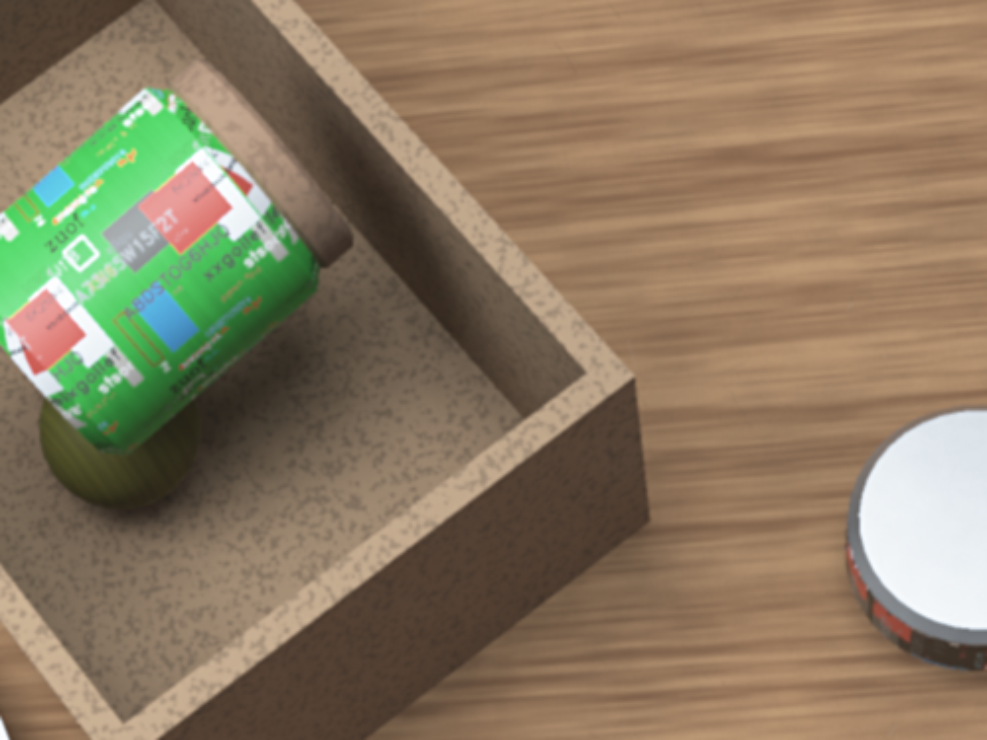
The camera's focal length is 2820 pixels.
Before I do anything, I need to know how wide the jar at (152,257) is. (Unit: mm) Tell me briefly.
I'd estimate 107 mm.
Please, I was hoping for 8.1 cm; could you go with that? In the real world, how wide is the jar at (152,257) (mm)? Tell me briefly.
Probably around 107 mm.
